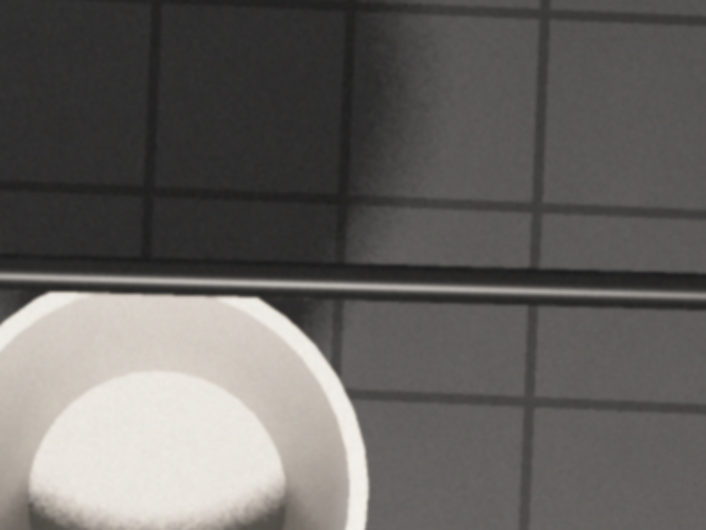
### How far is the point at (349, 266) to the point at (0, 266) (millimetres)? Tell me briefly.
roughly 59 mm

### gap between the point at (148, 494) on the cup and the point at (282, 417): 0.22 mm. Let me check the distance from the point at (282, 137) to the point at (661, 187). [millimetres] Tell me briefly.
Approximately 77 mm.

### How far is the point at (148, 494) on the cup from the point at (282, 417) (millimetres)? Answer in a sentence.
About 36 mm, going by the photo. Is 0.22 mm a typo?

